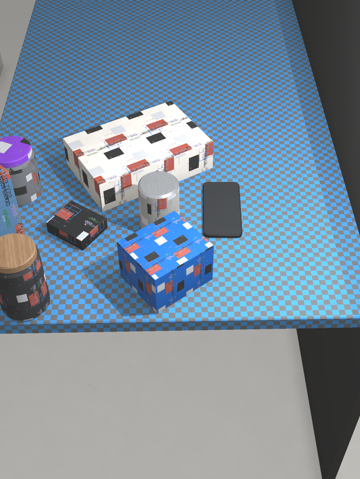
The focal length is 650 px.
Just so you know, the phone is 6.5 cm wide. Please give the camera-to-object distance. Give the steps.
Real size ≈ 6.5 cm (given)
Edges: (203, 210), (240, 210)
Apparent size = 240 − 203 = 37 px
Depth = focal length × real size / apparent size = 650 × 6.5 / 37 = 114.2 cm
